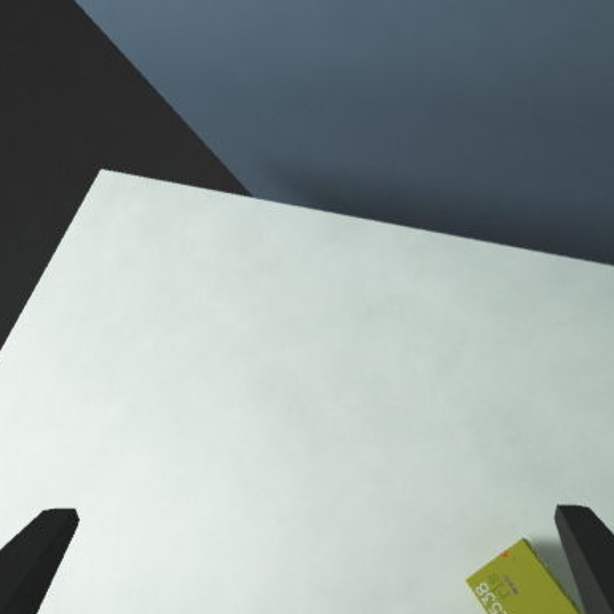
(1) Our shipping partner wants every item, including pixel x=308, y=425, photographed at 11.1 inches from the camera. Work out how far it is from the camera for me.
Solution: around 17.6 inches
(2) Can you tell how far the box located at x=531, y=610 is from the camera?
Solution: around 12 inches
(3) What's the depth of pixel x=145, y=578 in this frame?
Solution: around 18 inches
